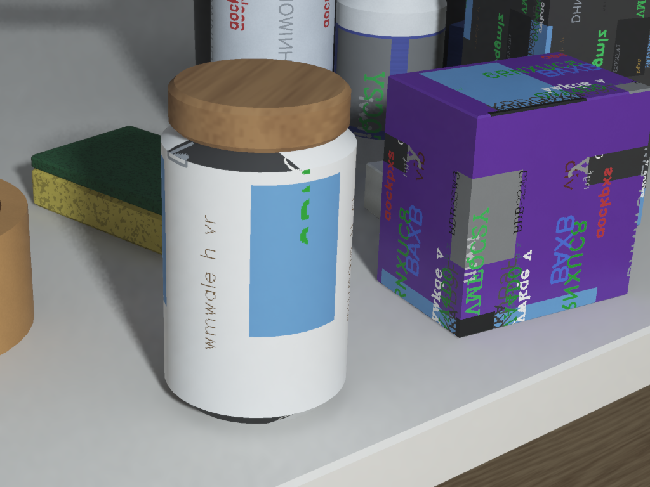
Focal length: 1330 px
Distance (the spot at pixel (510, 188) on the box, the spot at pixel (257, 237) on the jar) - 0.127 m
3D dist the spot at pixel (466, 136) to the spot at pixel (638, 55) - 0.146 m
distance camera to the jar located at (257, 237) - 0.43 m
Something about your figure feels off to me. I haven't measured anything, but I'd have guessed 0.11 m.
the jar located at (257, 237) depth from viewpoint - 0.43 m
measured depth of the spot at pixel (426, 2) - 0.684 m
